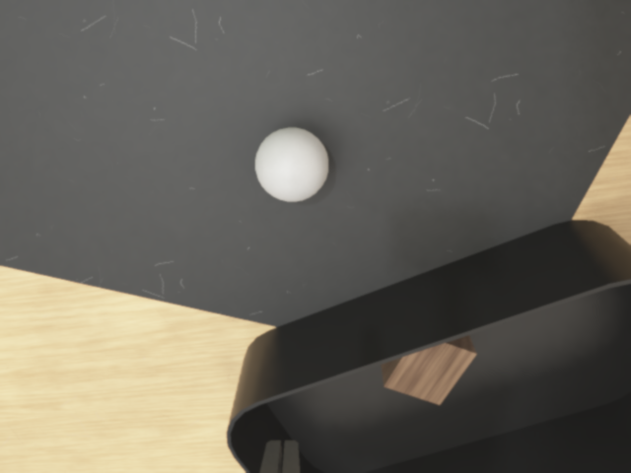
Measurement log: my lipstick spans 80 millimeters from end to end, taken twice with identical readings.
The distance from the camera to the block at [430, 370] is 316 millimeters.
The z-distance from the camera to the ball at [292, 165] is 244 millimeters.
